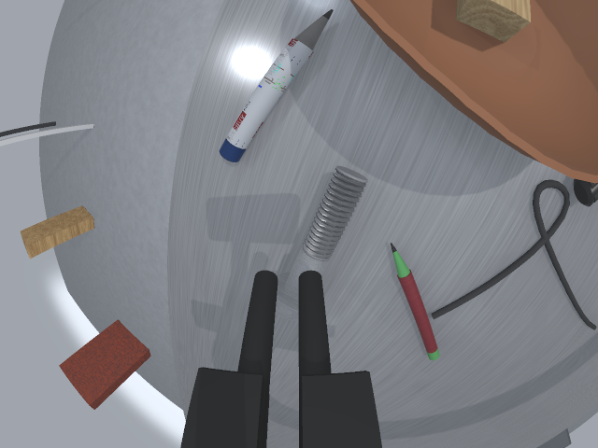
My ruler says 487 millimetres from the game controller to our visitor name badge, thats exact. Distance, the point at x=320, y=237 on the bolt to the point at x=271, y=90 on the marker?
Measured point to point, the point at x=320, y=237 on the bolt and the point at x=271, y=90 on the marker are 93 millimetres apart.

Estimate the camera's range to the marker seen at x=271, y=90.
The camera is separated from the marker seen at x=271, y=90 by 126 millimetres.

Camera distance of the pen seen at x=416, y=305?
Along the camera's viewing axis, the pen seen at x=416, y=305 is 146 millimetres out.

